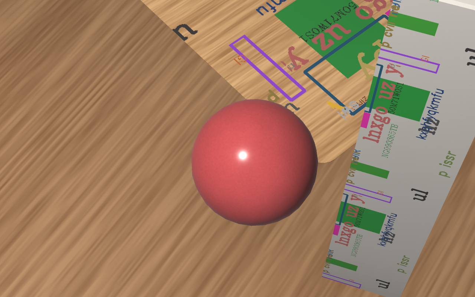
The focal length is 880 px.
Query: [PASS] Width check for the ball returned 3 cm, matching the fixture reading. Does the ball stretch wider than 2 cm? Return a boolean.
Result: true
